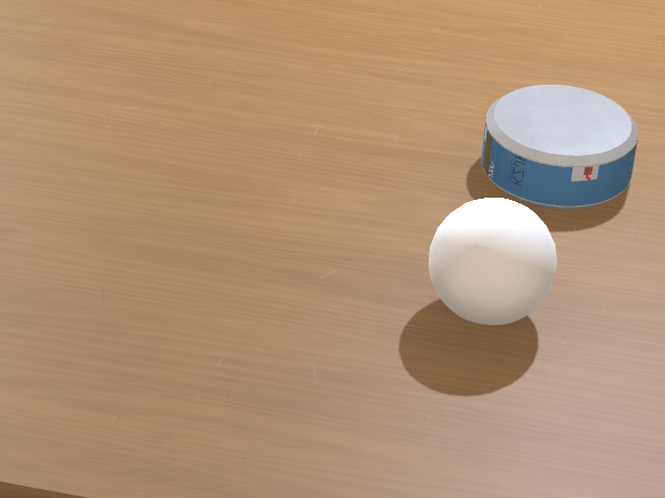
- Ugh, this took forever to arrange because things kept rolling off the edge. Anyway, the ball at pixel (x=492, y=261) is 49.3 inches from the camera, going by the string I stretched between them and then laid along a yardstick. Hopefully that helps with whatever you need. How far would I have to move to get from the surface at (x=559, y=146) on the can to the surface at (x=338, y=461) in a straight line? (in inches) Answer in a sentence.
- The direct distance between the surface at (x=559, y=146) on the can and the surface at (x=338, y=461) works out to 13.7 inches.
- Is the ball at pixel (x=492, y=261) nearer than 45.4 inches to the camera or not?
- nope
